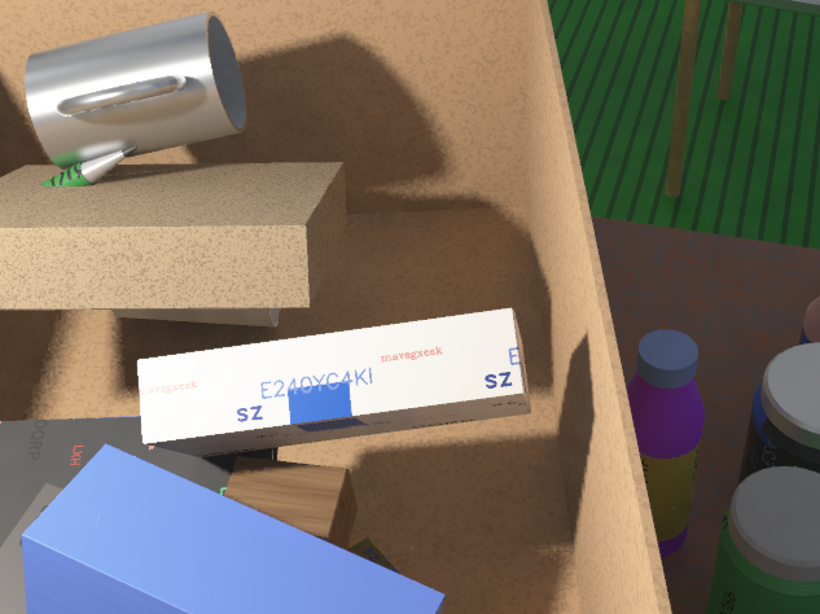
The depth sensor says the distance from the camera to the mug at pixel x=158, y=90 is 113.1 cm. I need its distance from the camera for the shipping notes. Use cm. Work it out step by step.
Depth ≈ 113.1 cm (given)
Answer: 113.1 cm
